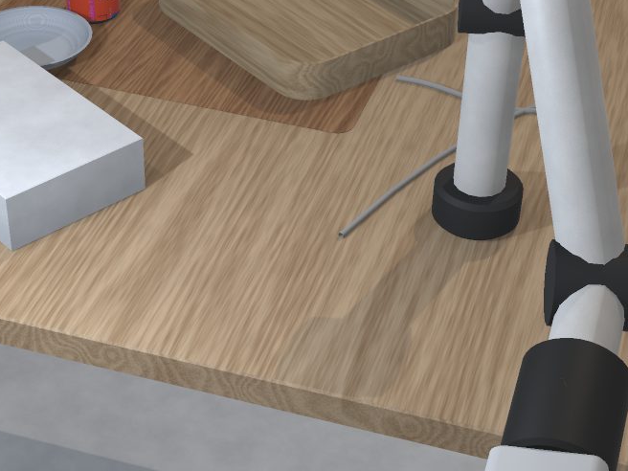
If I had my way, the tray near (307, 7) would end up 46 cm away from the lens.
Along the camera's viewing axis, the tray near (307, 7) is 145.8 cm out.
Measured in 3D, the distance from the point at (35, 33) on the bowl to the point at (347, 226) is 41.6 cm.
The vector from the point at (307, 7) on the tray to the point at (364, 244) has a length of 38.3 cm.
